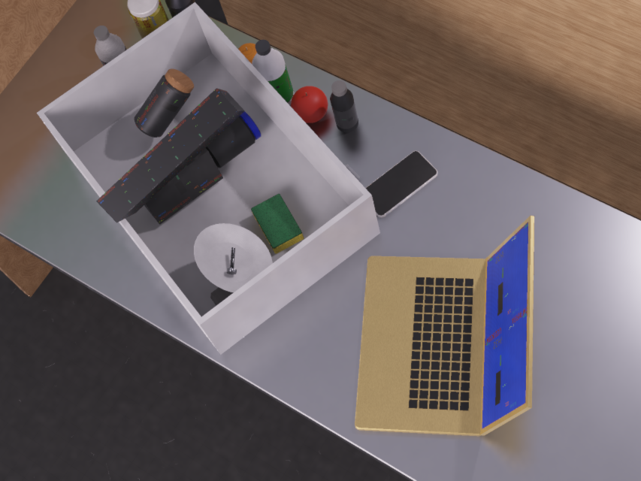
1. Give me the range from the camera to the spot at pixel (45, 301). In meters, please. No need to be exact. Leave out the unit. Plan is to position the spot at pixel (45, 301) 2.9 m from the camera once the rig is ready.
3
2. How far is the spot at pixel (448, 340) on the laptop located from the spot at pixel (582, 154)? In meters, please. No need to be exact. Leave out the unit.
0.8
